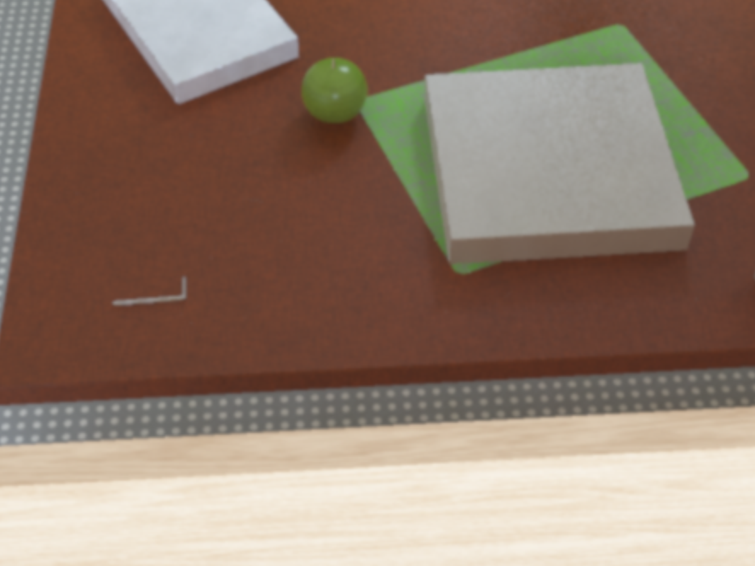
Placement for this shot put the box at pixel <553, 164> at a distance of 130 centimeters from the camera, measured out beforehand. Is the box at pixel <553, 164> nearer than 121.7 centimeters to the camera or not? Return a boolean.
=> false
